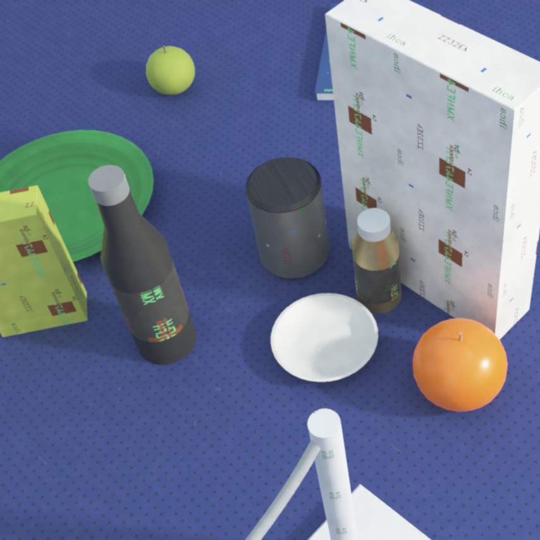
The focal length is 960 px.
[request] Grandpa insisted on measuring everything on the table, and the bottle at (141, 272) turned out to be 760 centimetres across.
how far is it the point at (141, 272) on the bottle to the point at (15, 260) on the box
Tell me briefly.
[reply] approx 14.6 centimetres
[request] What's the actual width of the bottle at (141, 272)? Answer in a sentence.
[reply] That 760 centimetres doesn't fit this picture. I'd estimate 5.8 centimetres.
